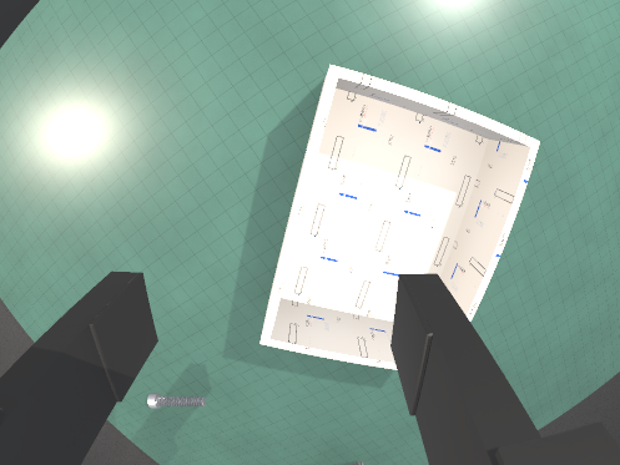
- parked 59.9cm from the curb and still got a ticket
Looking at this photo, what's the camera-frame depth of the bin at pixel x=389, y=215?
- 26cm.
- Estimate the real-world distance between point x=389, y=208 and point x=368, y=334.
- 9.5cm.
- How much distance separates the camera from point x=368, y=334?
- 26cm.
